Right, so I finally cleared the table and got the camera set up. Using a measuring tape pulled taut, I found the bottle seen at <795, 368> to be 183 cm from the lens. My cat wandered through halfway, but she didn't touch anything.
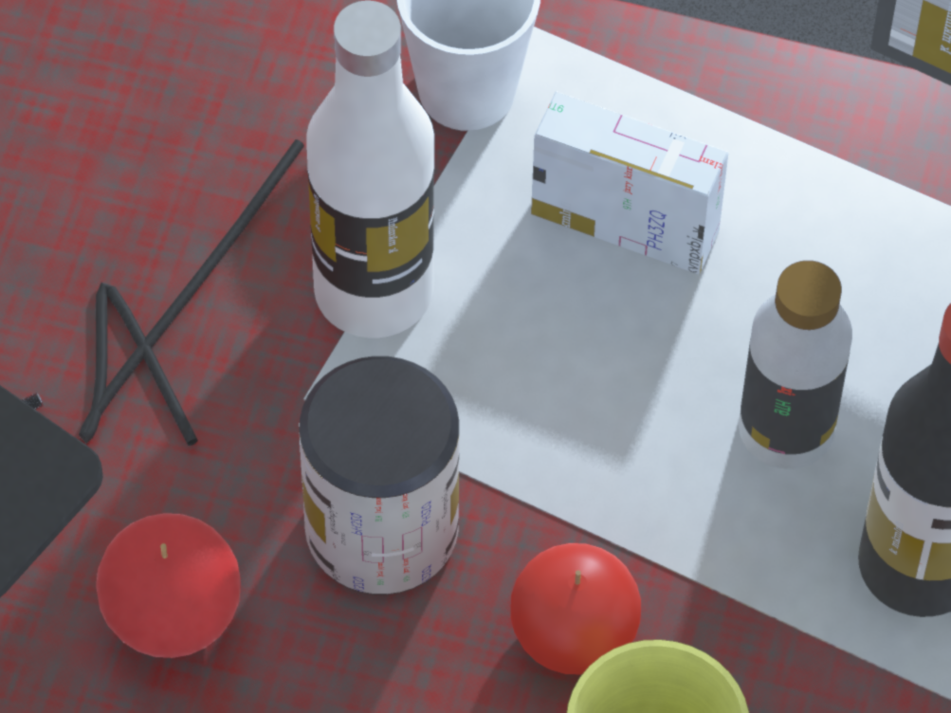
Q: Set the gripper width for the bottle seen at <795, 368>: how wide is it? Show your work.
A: Depth = 183.0 cm (given)
Opposite edges: (748, 356), (846, 372)
Size in the image = sqrt((846 - 748)**2 + (372 - 356)**2) = 99 px
Focal length ~ 3960 px
Physical size = depth * size in the image / focal length = 183.0 * 99 / 3960 = 4.6 cm
